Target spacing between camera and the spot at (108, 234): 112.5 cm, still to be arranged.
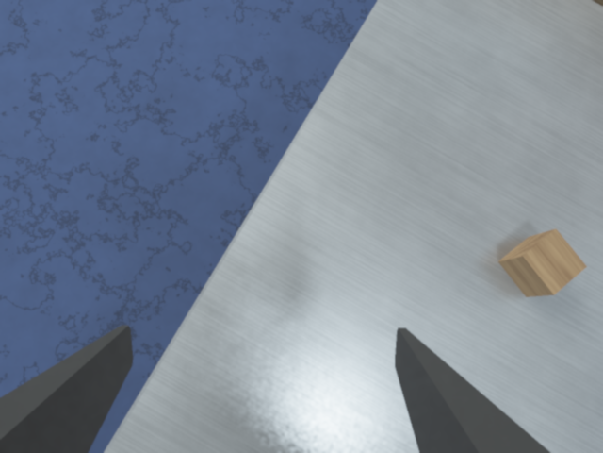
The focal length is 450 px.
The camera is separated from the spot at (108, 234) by 106.2 cm.
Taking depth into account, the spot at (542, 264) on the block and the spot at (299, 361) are 14.6 cm apart.
